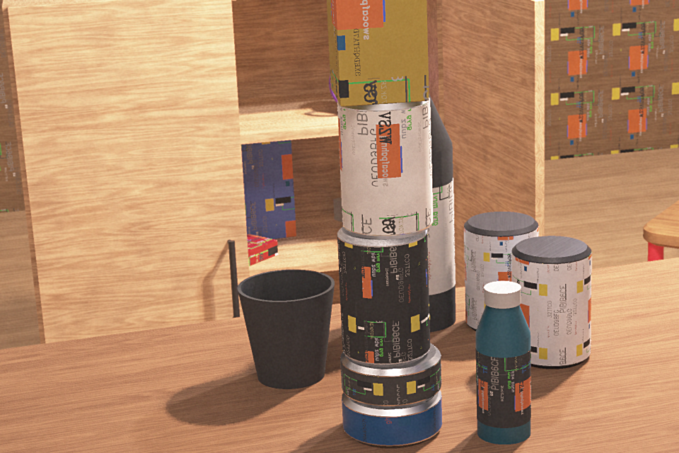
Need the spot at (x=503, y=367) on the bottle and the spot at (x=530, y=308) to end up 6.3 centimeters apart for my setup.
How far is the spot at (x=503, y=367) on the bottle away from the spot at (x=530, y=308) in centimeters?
16.4

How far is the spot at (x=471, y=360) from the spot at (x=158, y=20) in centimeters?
100

